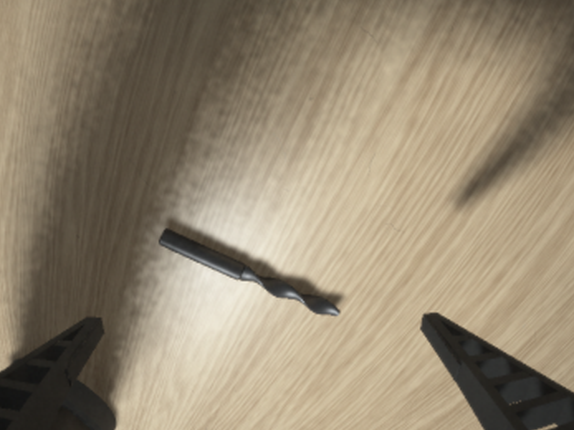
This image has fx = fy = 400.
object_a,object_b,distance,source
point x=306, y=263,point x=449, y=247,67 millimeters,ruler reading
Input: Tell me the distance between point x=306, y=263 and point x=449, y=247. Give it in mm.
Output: 67
